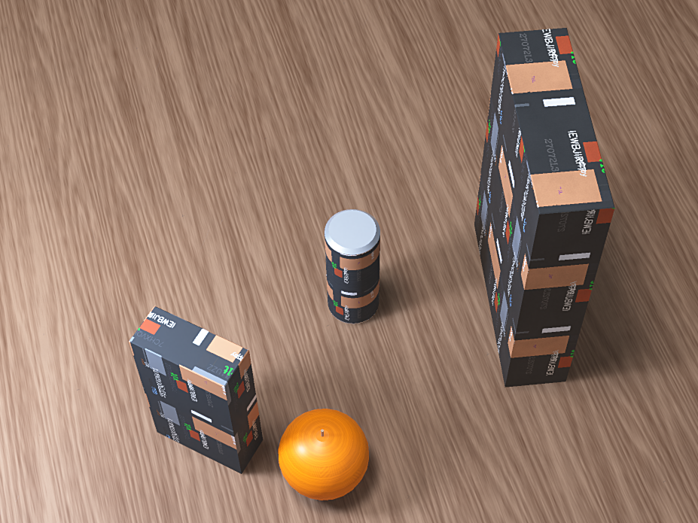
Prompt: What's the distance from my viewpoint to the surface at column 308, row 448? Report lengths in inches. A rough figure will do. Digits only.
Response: 44

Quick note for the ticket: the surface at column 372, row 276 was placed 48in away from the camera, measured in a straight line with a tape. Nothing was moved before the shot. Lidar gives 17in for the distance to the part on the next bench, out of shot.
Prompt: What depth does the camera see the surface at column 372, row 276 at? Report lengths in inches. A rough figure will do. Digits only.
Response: 48

